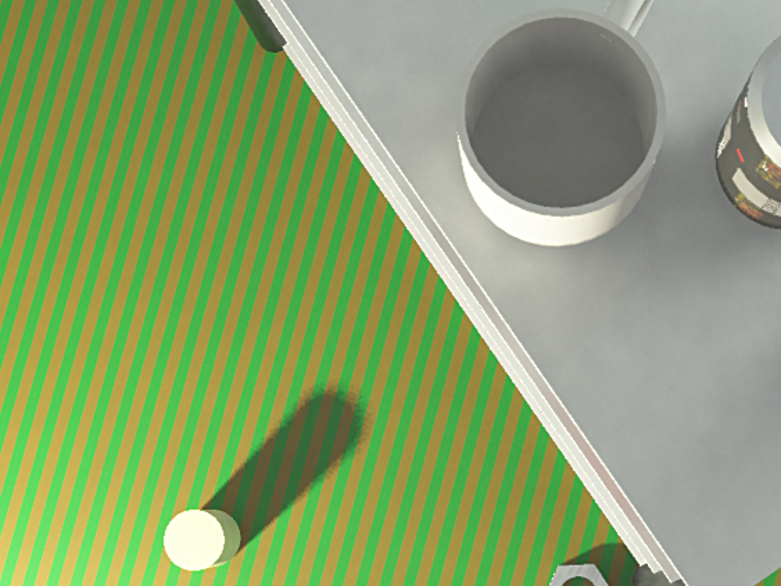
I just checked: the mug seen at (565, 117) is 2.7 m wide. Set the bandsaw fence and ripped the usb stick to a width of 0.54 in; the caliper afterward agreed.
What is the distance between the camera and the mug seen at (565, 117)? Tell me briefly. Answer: Estimated at 34.7 in.
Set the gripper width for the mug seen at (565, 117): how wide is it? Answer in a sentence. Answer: About 2.7 in, going by the photo. Is 2.7 m a typo?
